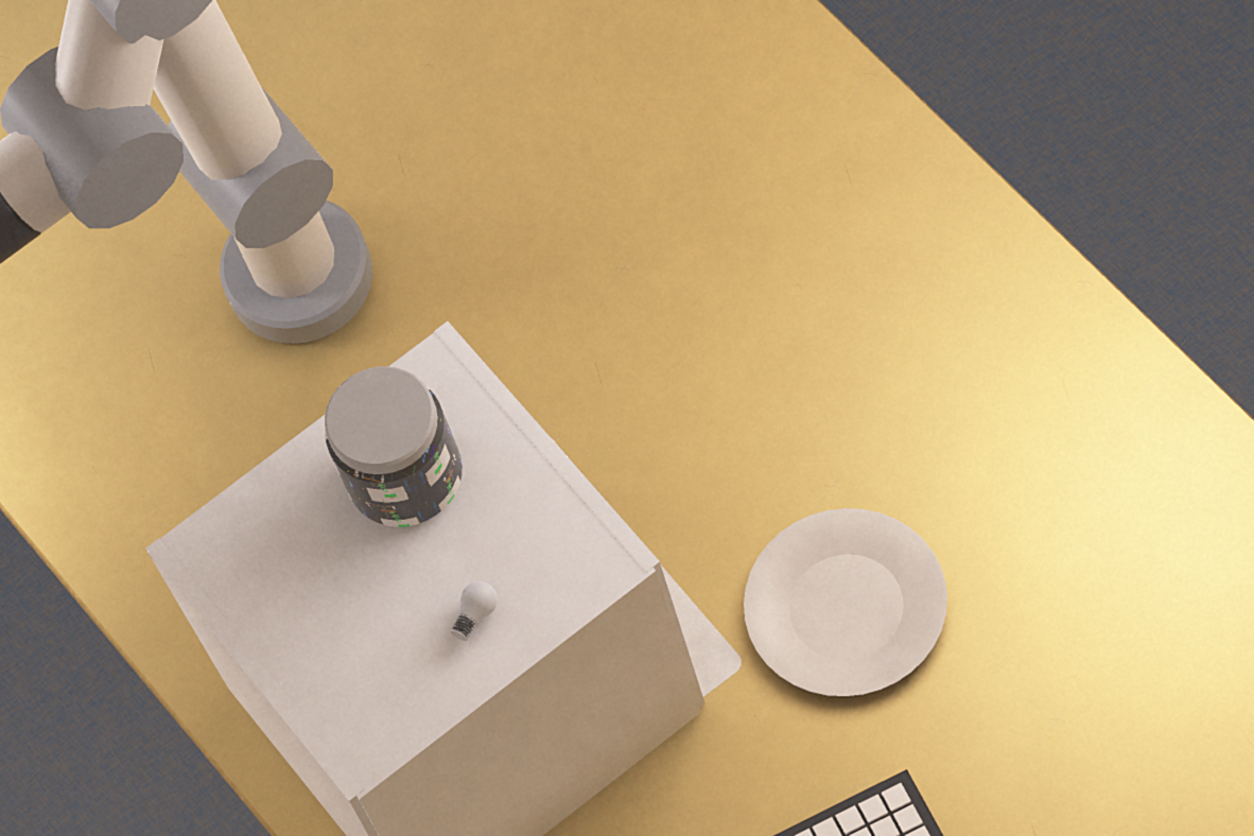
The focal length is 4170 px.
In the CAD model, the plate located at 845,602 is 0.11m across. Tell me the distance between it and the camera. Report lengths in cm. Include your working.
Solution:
True size ≈ 11.0 cm (from the question)
Edges: (744, 602), (946, 602)
Size in pixels = 946 − 744 = 202 px
Depth = focal length × true size ÷ size in pixels = 4170 × 11.0 ÷ 202 = 227.1 cm
